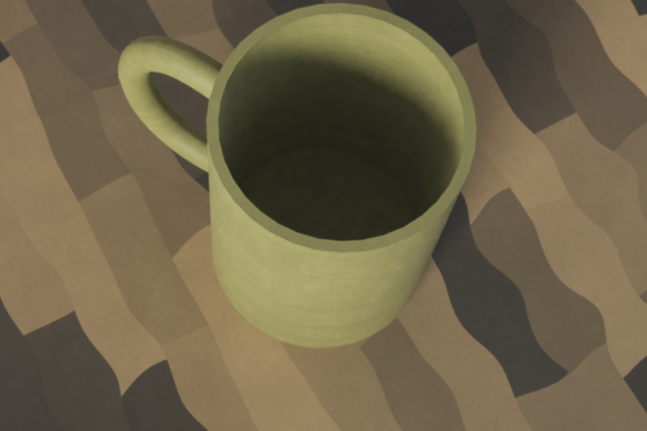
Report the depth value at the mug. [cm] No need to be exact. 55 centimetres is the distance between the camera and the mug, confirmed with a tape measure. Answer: 55 centimetres, going by the figure you gave.
